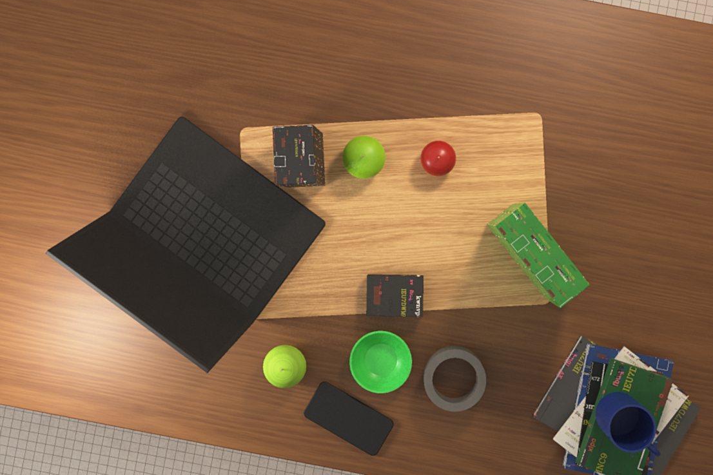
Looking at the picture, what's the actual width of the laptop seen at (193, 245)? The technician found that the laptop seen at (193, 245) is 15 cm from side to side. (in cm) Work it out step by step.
Physical span: about 15.0 cm (given)
So the width is 15.0 cm.
